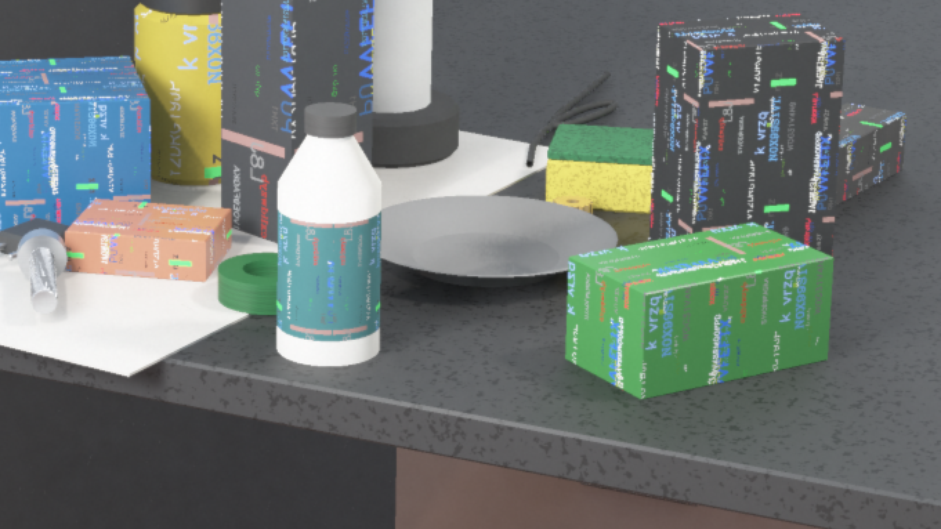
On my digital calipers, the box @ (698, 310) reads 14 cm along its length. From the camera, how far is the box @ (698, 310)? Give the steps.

True span ~ 14.0 cm, as given
Edge pixels: (567, 335), (830, 286)
Span in the image = sqrt((830 - 567)**2 + (335 - 286)**2) = 268 px
Focal length ~ 3210 px
Depth = focal length * true span / span in the image = 3210 * 14.0 / 268 = 167.7 cm
